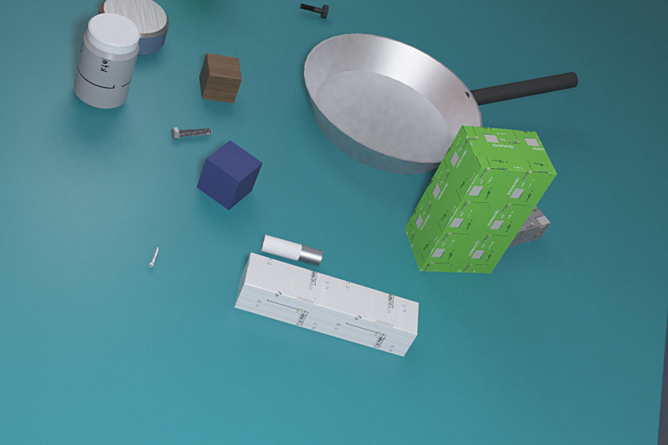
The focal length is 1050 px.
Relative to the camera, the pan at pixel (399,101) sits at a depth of 1.39 m.
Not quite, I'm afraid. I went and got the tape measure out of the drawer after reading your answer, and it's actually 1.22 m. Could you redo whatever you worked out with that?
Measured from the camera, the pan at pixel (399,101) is 1.22 m away.
